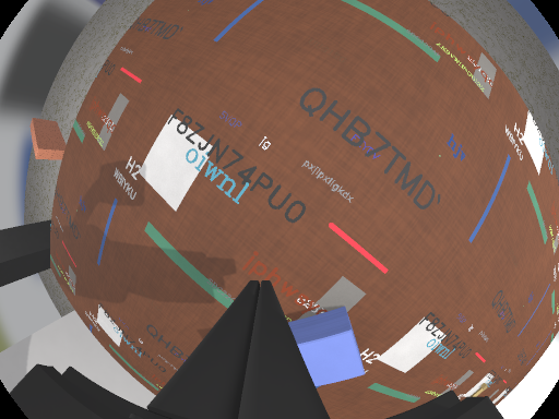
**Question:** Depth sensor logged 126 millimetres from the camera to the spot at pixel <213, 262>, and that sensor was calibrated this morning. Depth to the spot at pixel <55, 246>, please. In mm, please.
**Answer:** It's 170 millimetres away.

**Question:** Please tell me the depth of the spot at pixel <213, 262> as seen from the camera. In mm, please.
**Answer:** 126 millimetres.

